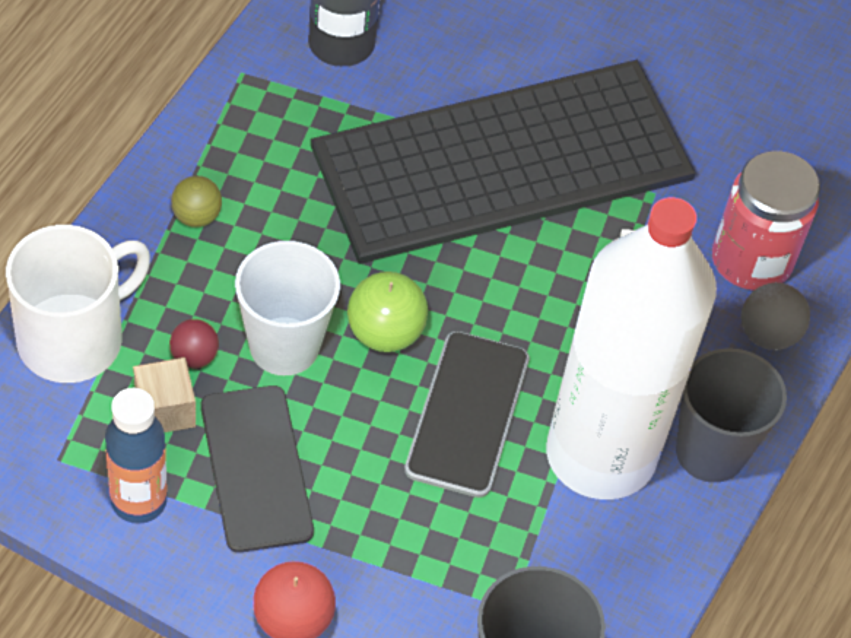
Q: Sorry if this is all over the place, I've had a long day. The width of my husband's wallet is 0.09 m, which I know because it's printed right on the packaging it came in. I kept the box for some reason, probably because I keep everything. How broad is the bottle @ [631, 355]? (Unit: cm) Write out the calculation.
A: Distance ≈ 156.3 cm
Edge pixels: (576, 328), (691, 366)
Size in pixels = √((691 - 576)² + (366 - 328)²) = 121 px
Focal length ≈ 2190 px
Real size = distance × size in pixels / focal length = 156.3 × 121 / 2190 = 8.6 cm
